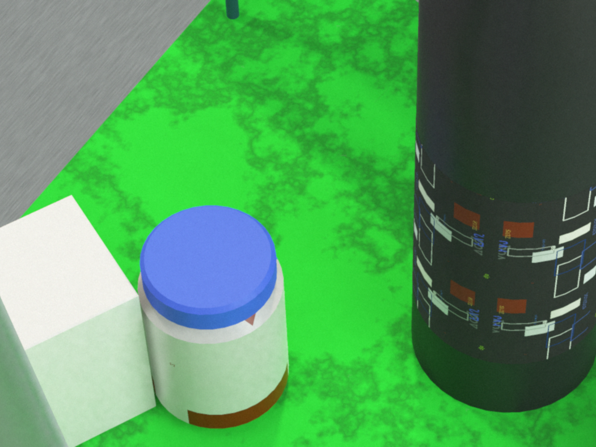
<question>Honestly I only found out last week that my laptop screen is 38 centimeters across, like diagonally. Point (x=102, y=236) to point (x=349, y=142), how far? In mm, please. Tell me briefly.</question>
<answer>135 millimeters</answer>
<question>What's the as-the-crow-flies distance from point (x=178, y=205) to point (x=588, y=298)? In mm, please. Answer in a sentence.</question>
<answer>The distance is about 230 millimeters.</answer>
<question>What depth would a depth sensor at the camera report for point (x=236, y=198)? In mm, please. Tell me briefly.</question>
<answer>Depth: 1021 millimeters.</answer>
